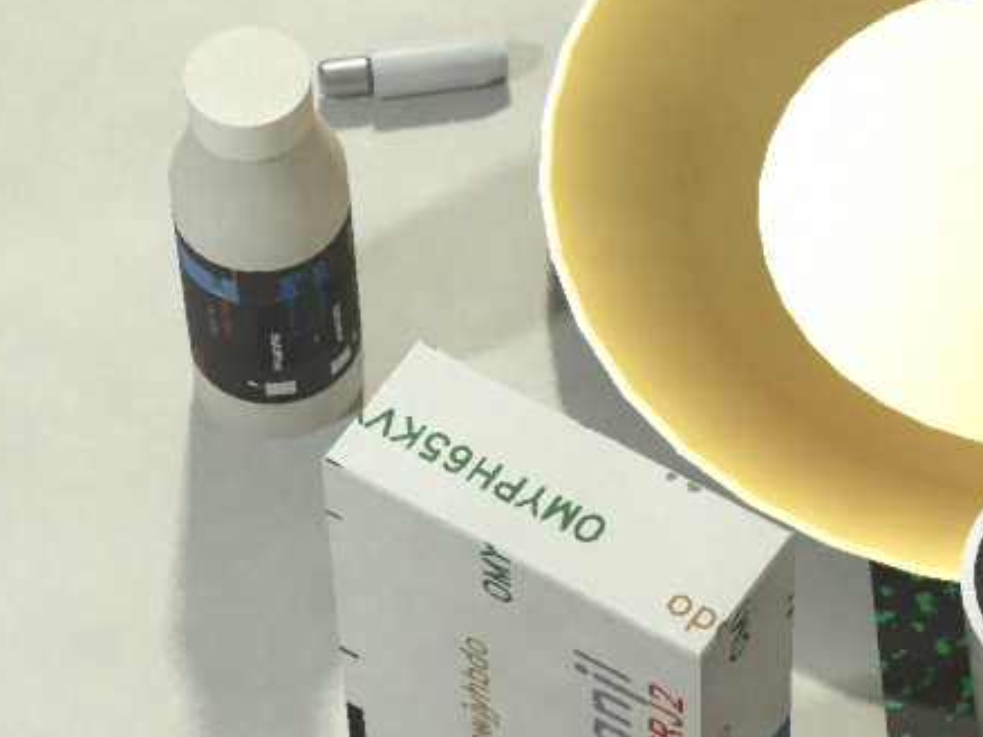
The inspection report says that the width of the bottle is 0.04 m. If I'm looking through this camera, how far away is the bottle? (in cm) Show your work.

True size = 4.0 cm (given)
Opposite edges: (178, 243), (349, 222)
Size in the image = √((349 − 178)² + (243 − 222)²) = 172 px
Focal length ≈ 5500 px
Distance = focal length × true size ÷ size in the image = 5500 × 4.0 ÷ 172 = 127.9 cm
